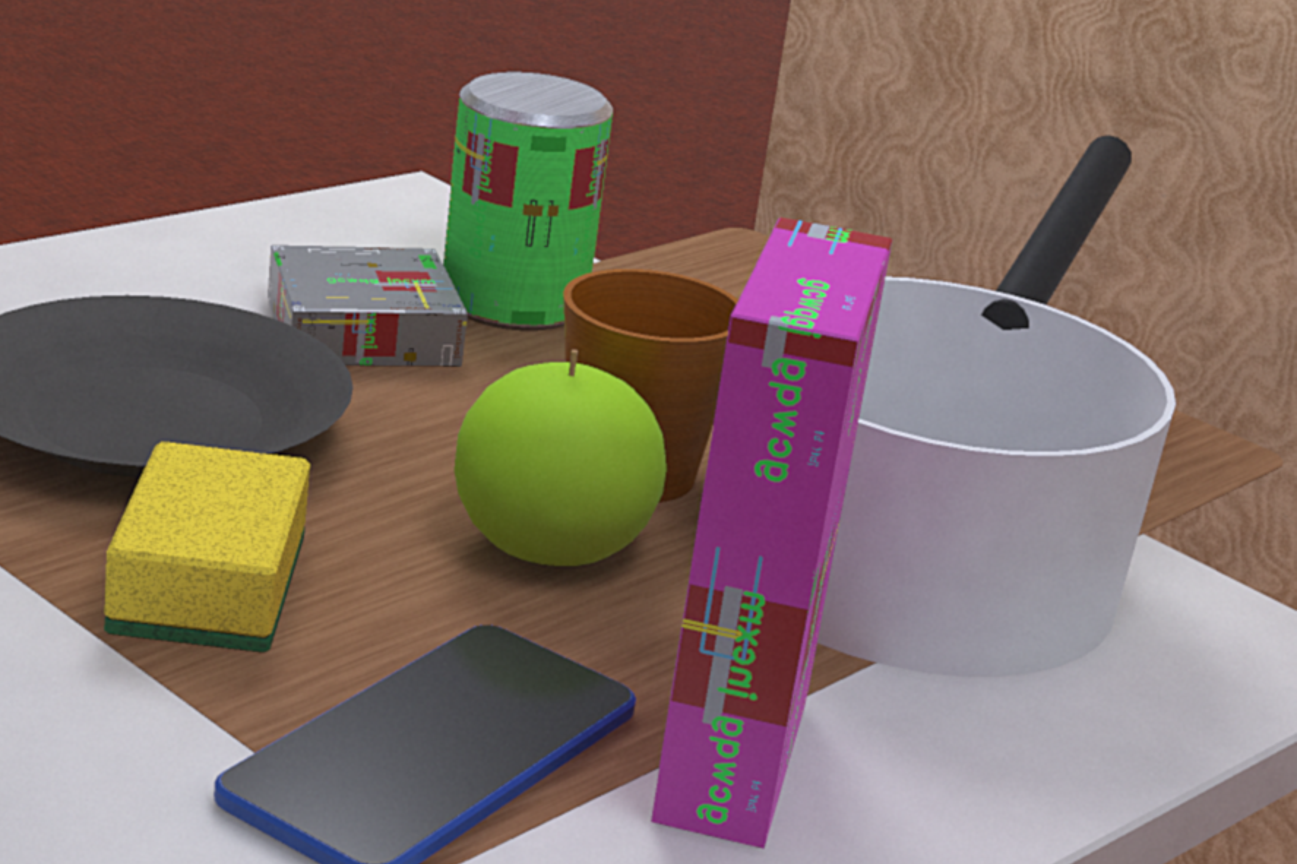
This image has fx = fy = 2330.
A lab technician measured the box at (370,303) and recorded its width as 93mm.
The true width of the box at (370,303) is 93mm.
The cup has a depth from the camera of 947mm.
